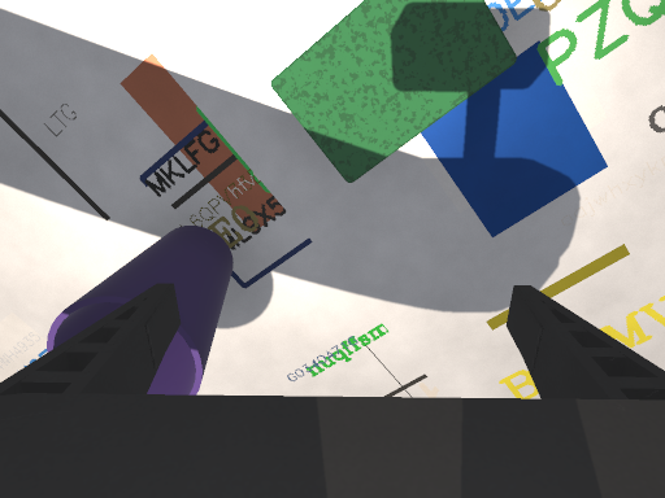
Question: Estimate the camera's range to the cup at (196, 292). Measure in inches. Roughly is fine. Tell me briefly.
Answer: The depth at the cup at (196, 292) is 9in.

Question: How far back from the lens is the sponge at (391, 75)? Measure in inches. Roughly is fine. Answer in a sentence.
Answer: The distance between the lens and the sponge at (391, 75) is 9in.

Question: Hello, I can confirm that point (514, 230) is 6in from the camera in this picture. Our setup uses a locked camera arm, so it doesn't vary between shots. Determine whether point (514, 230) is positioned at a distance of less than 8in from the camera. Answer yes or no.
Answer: Yes

